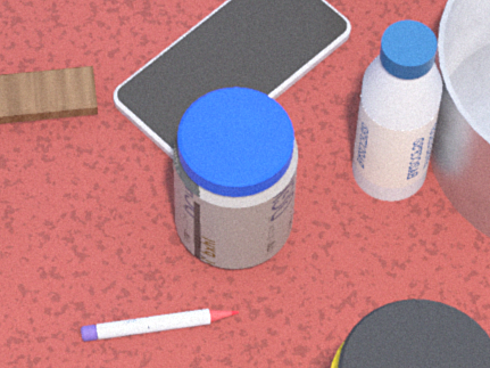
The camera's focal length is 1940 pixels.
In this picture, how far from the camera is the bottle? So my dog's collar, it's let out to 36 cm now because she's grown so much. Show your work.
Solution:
Physical size ≈ 4.3 cm
Edge pixels: (359, 105), (437, 115)
Size in the image = sqrt((437 - 359)^2 + (115 - 105)^2) = 79 px
Distance from the camera = focal length * physical size / size in the image = 1940 * 4.3 / 79 = 105.6 cm
